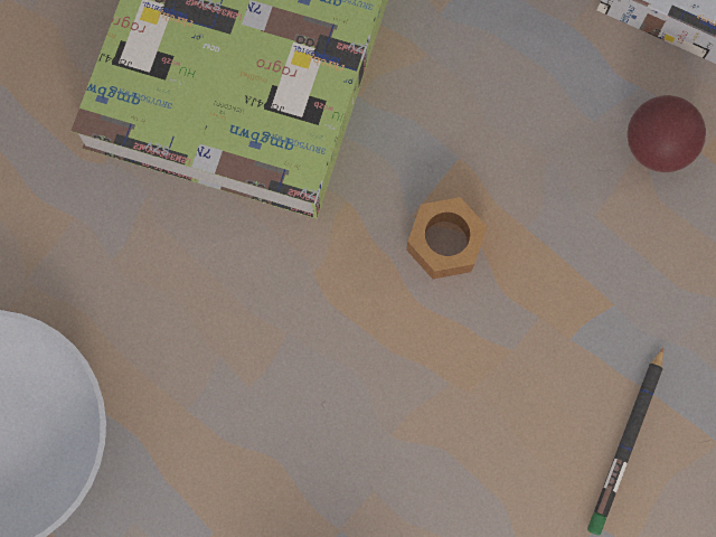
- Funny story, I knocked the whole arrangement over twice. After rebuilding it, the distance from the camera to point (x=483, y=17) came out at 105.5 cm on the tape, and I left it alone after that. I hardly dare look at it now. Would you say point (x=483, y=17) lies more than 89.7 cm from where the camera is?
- Yes.
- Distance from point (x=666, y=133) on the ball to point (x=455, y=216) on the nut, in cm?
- I get 17 cm.
